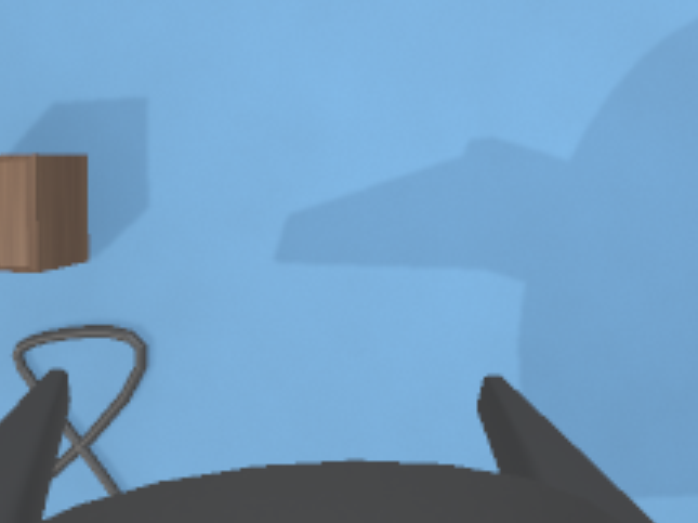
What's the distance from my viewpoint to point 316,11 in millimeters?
149 mm

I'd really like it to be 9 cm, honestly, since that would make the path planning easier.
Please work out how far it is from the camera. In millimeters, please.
149 mm

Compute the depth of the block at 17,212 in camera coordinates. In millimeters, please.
140 mm

